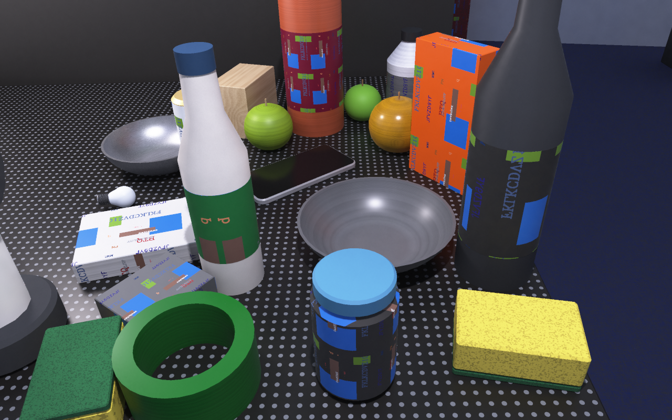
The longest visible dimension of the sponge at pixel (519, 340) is 9.9 cm.
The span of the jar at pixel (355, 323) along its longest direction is 11.5 cm.
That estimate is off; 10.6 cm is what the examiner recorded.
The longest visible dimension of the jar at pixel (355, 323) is 10.6 cm.
